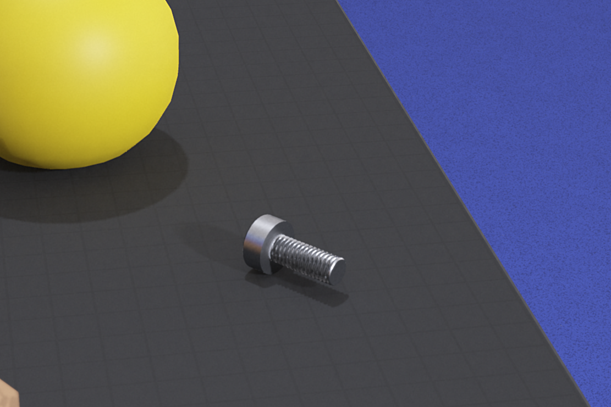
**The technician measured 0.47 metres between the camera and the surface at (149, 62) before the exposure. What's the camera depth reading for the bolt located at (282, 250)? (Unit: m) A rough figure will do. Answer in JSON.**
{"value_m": 0.44}

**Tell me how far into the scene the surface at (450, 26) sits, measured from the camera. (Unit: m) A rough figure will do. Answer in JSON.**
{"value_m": 3.07}

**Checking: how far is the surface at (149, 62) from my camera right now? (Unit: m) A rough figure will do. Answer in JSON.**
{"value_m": 0.47}

